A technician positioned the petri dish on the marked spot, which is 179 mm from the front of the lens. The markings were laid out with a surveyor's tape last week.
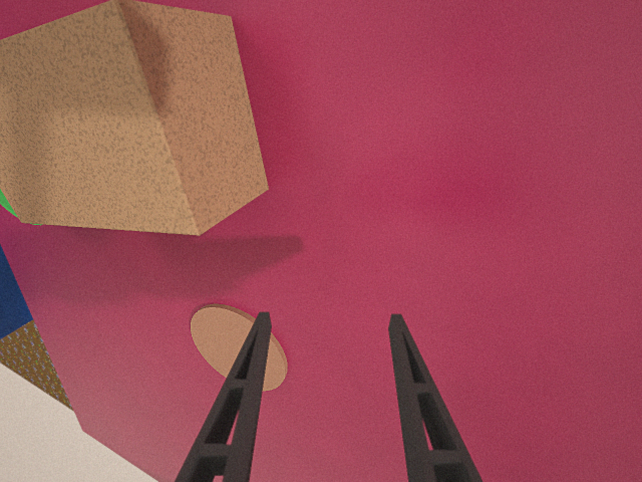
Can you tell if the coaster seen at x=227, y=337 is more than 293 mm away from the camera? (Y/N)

N

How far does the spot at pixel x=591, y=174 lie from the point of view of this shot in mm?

112 mm

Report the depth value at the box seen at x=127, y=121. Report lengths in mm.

109 mm

